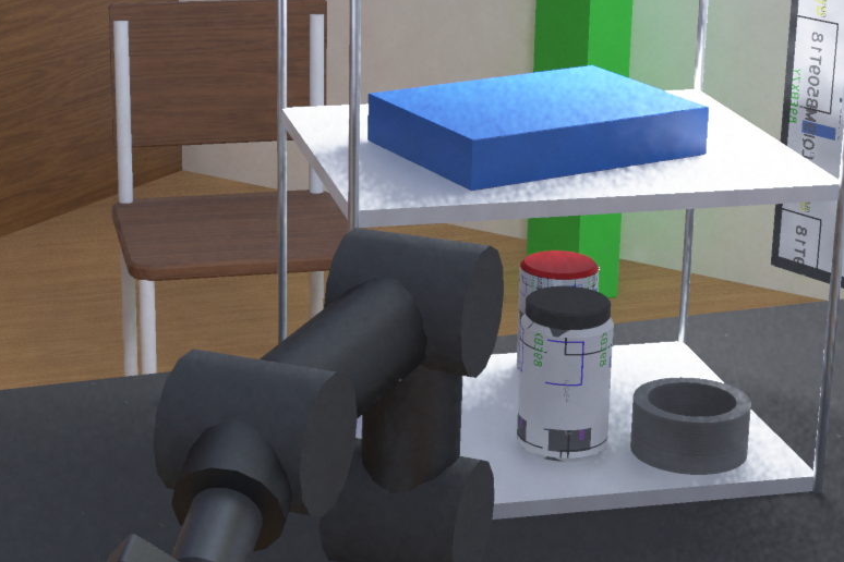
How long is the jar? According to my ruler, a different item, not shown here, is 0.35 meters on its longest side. 0.15 meters
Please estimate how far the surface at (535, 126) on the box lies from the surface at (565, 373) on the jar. 0.22 meters
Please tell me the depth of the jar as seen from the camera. 1.65 meters
